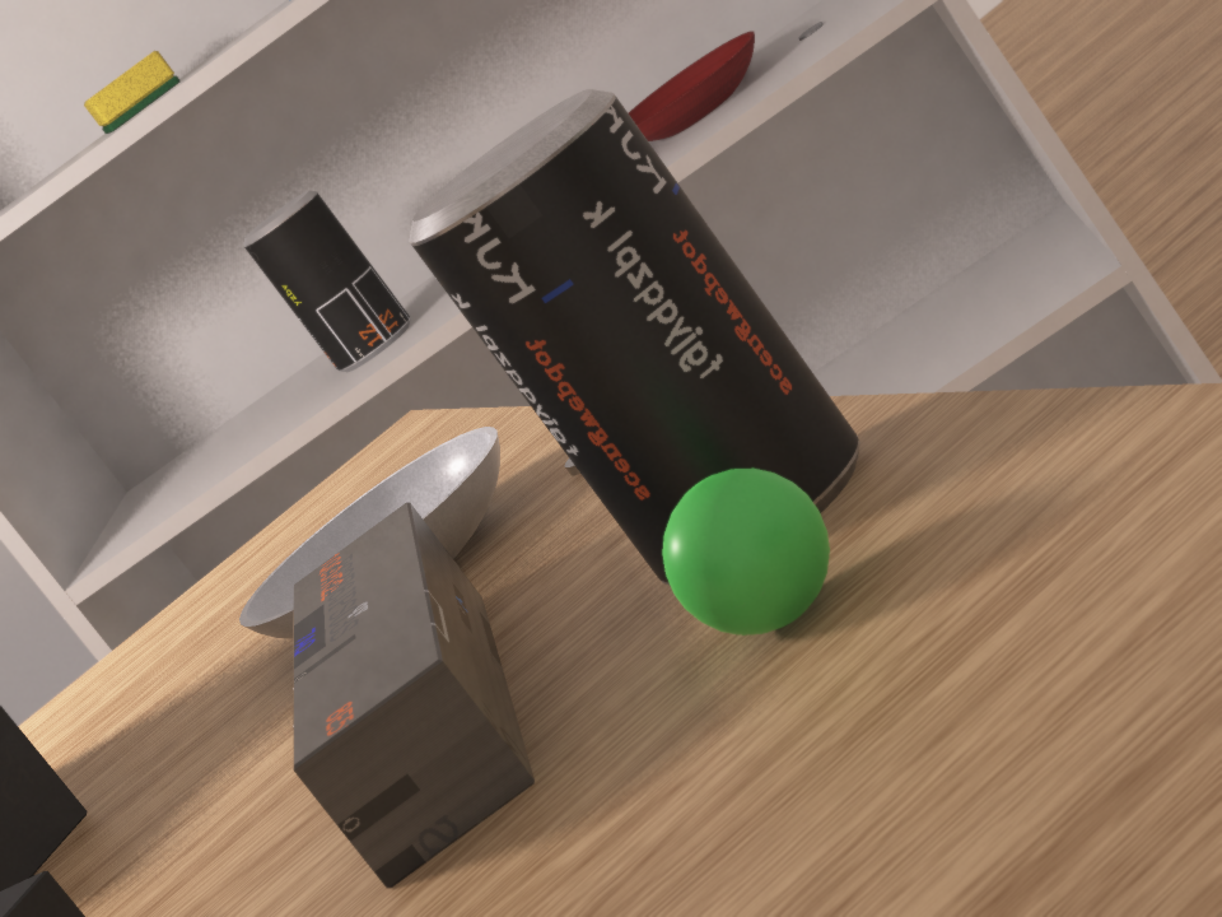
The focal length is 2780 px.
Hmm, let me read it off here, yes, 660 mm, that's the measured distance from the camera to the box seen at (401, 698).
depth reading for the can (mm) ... 688
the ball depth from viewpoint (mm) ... 629
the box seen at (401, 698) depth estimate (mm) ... 660
